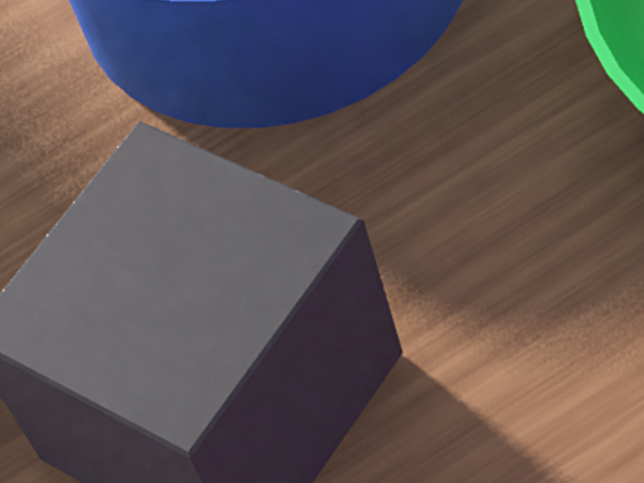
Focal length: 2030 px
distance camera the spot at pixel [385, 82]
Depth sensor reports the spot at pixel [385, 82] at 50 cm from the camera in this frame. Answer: 50 cm
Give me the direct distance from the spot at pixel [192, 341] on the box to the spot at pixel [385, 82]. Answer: 12.1 cm
